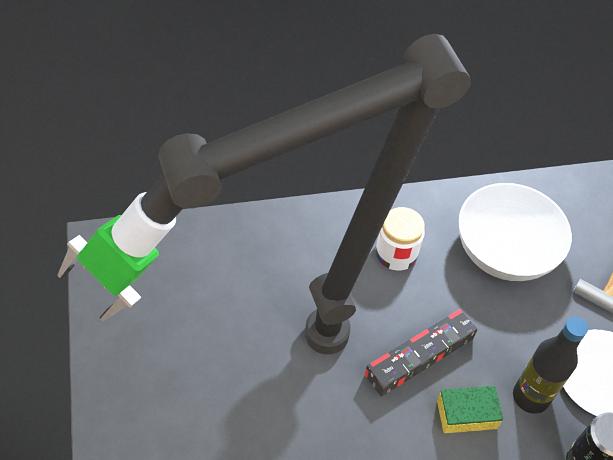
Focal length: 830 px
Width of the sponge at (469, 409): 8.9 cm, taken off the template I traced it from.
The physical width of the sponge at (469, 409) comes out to 8.9 cm.
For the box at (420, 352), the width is 6.9 cm.
